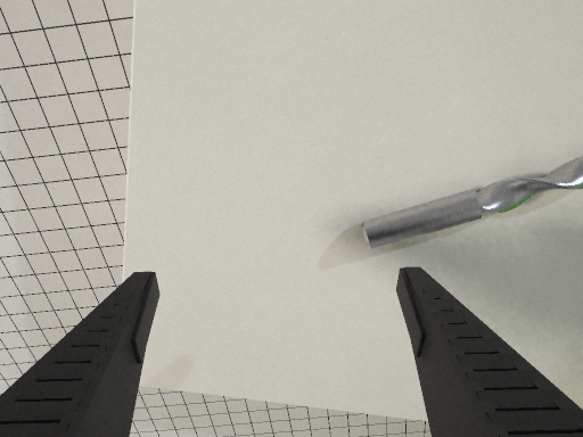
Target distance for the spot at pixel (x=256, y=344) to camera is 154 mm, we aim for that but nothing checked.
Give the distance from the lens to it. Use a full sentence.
Seen from the camera, the spot at pixel (x=256, y=344) lies at a depth of 203 mm.
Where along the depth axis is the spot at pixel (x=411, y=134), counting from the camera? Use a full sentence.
Seen from the camera, the spot at pixel (x=411, y=134) lies at a depth of 151 mm.
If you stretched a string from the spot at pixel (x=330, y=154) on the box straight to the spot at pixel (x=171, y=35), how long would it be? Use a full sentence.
In the real scene, the spot at pixel (x=330, y=154) on the box and the spot at pixel (x=171, y=35) are separated by 58 mm, point to point.
